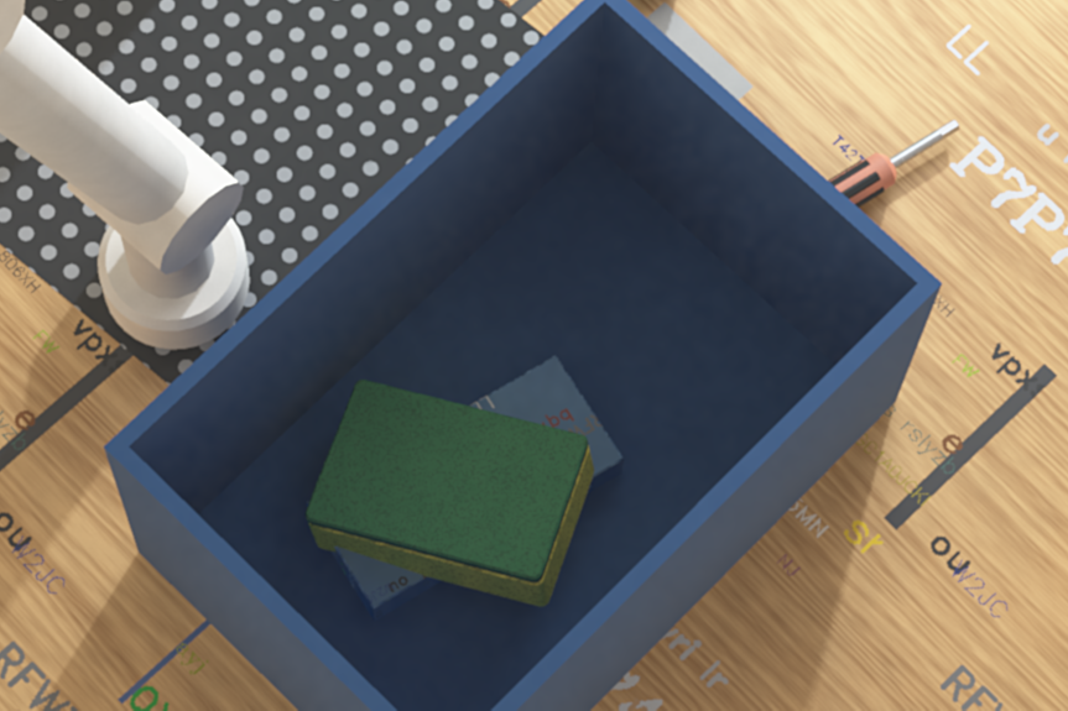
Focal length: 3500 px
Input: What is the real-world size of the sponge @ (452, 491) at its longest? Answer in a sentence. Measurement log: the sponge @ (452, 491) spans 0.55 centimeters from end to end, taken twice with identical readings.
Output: It looks closer to 12 centimeters, so I'd double-check that 0.55 centimeters.
